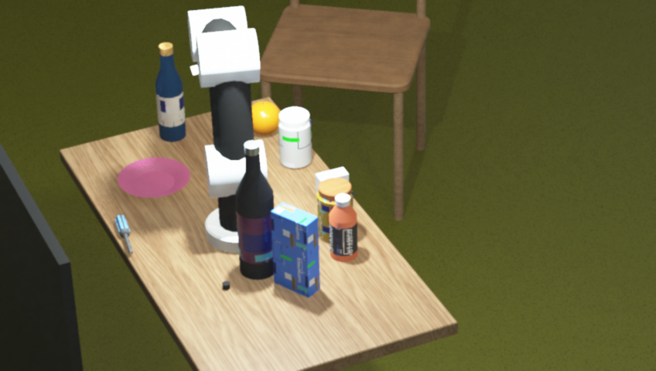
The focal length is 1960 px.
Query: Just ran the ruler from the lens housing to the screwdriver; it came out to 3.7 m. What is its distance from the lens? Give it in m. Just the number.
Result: 3.7
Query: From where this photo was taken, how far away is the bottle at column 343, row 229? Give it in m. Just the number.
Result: 3.6
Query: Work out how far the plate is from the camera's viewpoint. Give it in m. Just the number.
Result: 3.9
